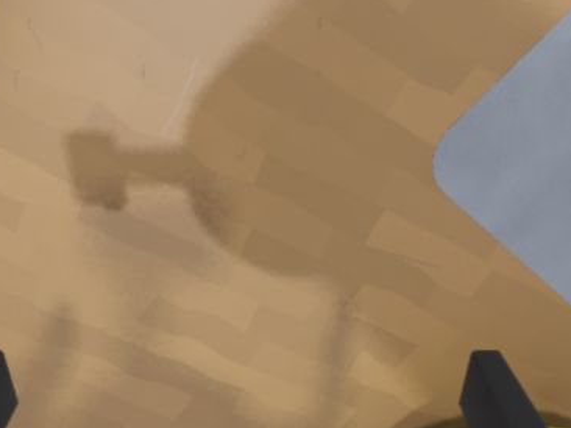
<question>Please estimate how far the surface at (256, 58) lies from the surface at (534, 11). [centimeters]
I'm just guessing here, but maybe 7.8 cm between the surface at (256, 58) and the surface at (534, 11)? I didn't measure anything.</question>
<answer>about 8.2 cm</answer>
